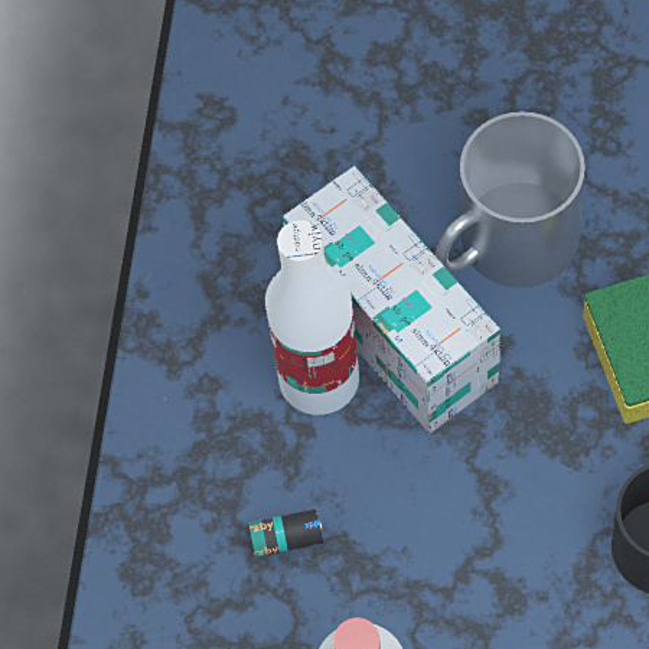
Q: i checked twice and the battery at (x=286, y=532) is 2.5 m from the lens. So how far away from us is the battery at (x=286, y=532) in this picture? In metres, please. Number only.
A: 2.5
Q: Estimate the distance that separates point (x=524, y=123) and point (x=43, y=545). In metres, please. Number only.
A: 1.08
